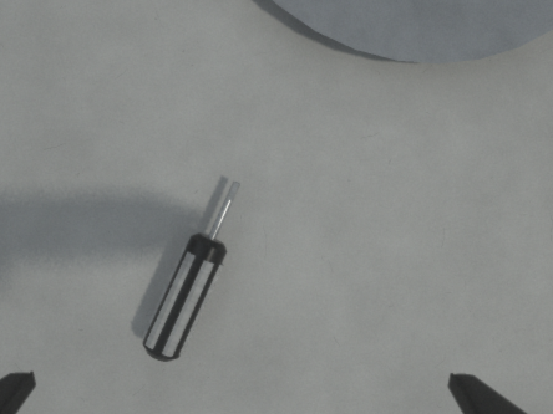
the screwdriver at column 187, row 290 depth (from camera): 196mm
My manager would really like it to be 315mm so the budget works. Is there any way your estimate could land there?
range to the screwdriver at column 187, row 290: 196mm
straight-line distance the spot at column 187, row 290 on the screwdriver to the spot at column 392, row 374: 128mm
